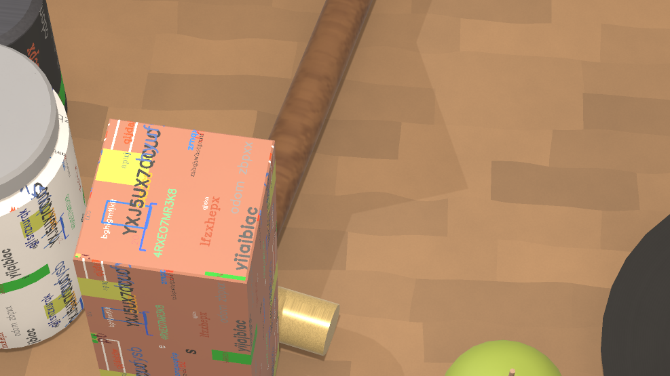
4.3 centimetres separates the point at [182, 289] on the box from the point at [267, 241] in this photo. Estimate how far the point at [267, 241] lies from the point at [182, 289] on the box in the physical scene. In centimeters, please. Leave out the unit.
4.3
